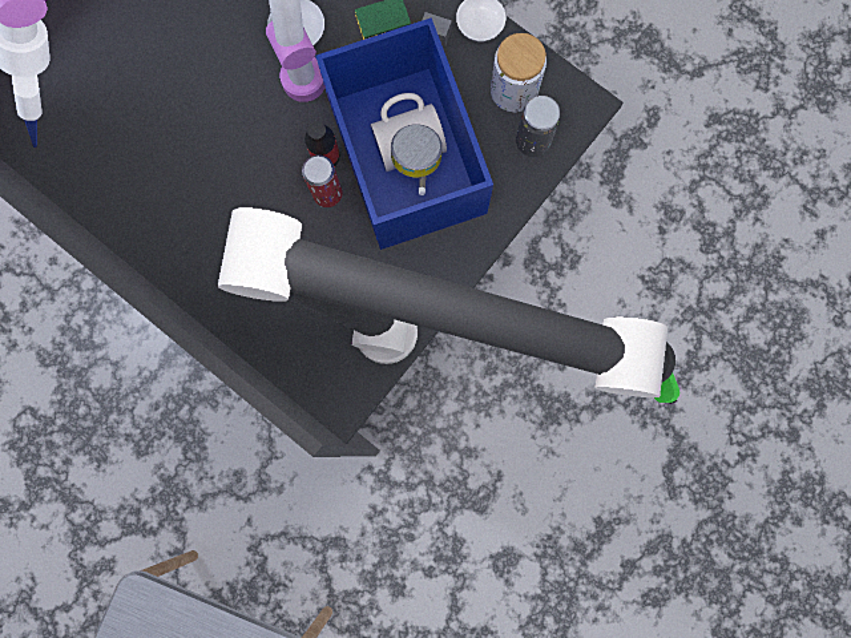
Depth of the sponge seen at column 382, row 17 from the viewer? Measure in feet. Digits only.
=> 5.2
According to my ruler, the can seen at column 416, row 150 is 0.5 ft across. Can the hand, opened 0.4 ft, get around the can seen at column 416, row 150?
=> no
